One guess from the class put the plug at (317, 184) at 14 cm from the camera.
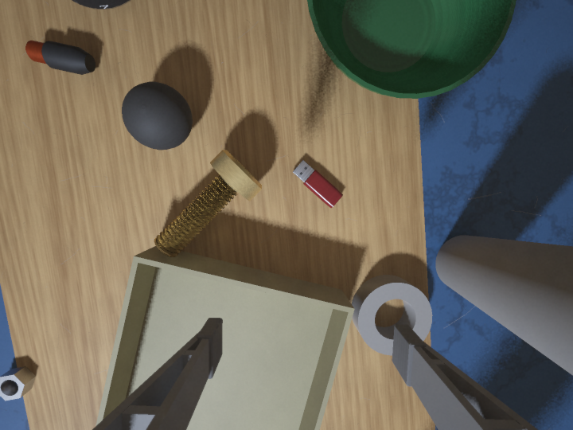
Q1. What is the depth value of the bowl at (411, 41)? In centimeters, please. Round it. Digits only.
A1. 20

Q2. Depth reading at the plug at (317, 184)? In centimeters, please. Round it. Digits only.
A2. 20

